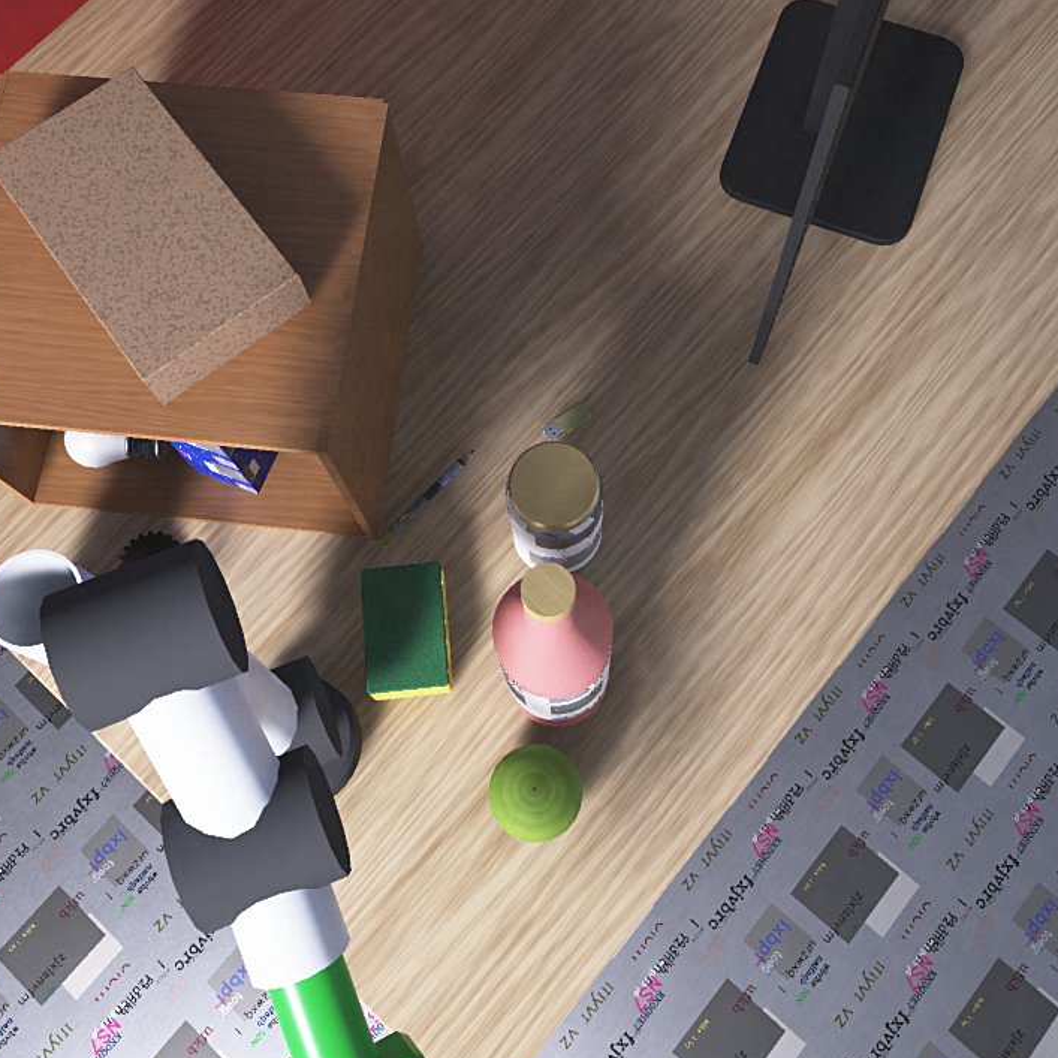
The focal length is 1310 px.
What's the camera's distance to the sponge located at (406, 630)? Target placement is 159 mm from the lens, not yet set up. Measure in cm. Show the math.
Real size ≈ 9.7 cm
Endpoints: (400, 566), (410, 697)
Apparent size = √((410 - 400)² + (697 - 566)²) = 131 px
Depth = focal length × real size / apparent size = 1310 × 9.7 / 131 = 97.0 cm
